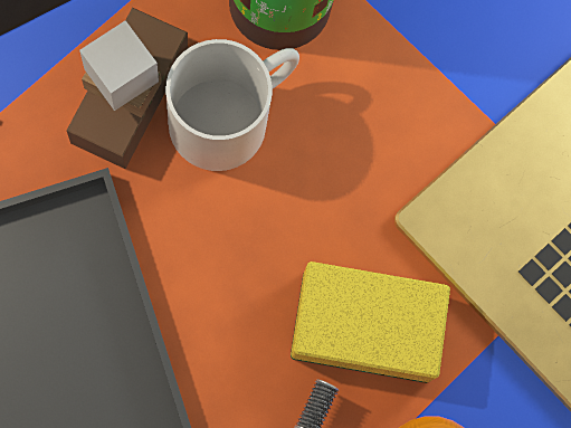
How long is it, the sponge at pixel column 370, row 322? 11.4 cm
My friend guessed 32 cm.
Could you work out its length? 11.4 cm
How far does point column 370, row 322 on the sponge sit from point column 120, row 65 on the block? 27.4 cm
